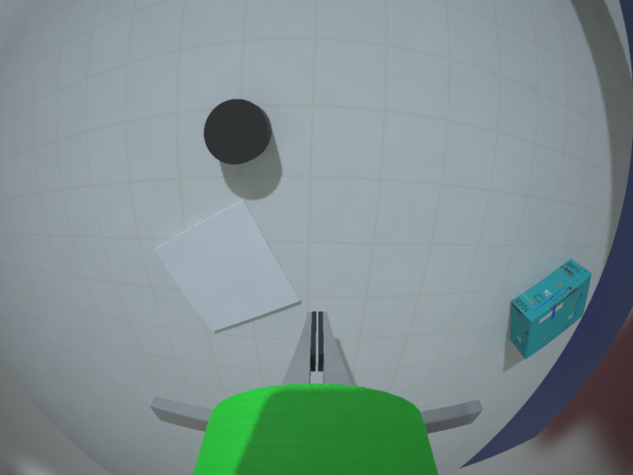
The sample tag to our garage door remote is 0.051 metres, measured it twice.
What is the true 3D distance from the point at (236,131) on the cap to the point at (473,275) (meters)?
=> 0.172
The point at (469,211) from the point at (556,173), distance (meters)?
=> 0.087
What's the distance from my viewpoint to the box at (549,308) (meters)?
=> 0.142
